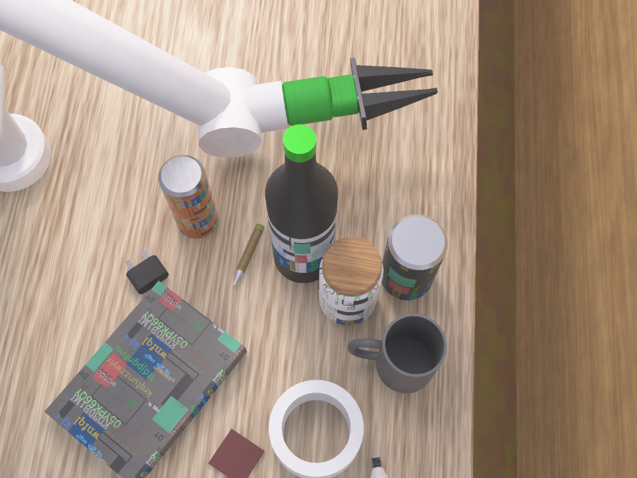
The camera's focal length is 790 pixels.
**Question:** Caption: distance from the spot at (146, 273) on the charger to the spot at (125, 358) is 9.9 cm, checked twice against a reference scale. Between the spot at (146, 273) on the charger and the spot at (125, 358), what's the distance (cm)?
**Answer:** 9.9

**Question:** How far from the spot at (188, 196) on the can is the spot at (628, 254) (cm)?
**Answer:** 61

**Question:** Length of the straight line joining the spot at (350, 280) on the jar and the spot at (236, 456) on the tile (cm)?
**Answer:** 22.5

